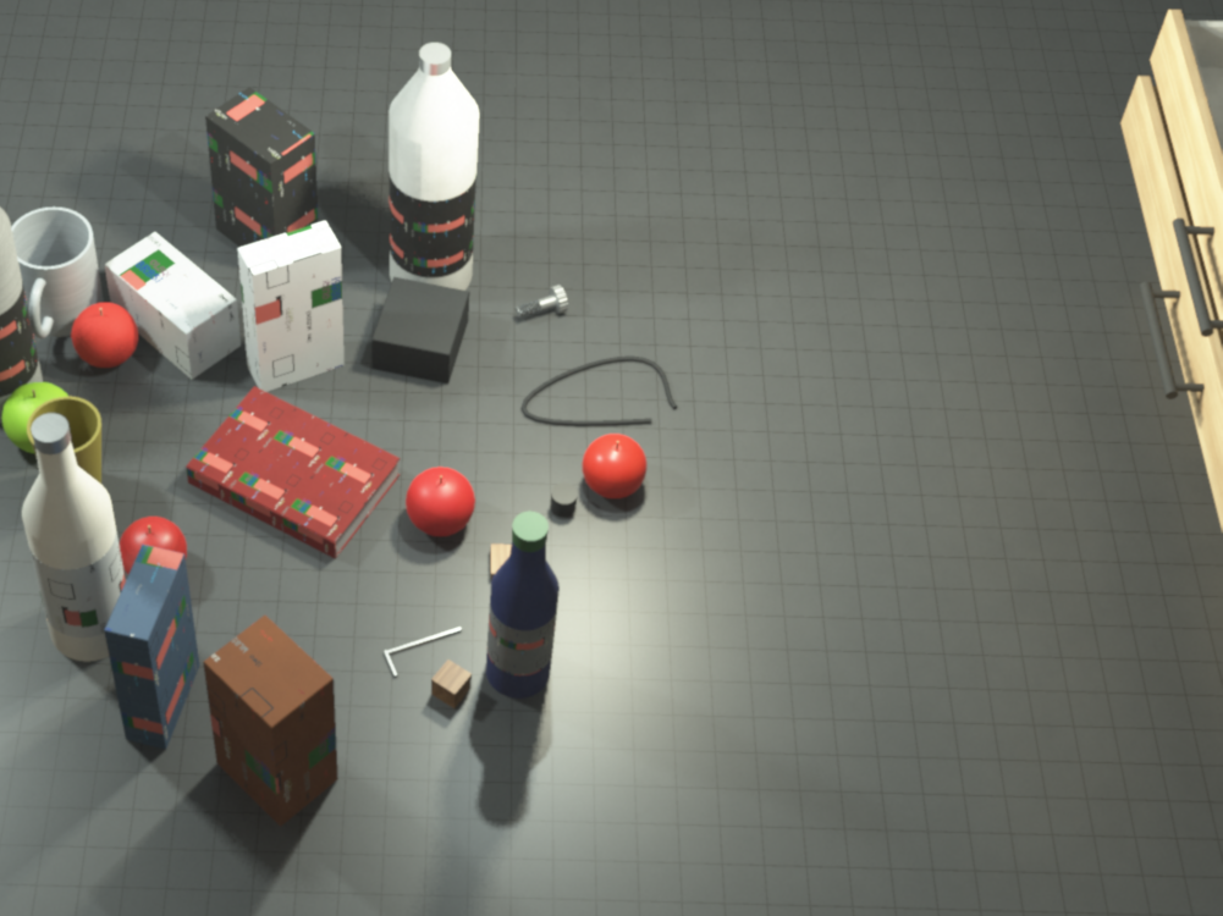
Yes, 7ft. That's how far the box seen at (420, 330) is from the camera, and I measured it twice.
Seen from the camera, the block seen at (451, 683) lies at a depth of 6.2ft.
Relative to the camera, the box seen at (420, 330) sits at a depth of 7ft.
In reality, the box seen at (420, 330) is 0.3ft wide.
